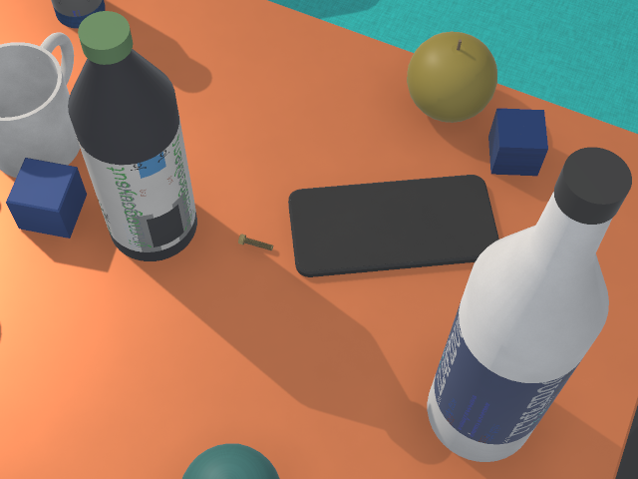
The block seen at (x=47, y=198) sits 28 inches from the camera.
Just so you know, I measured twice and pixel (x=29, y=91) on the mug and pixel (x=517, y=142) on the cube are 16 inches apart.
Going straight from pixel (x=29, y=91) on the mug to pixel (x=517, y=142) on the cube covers 16 inches.
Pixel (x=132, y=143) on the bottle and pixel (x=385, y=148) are 10 inches apart.
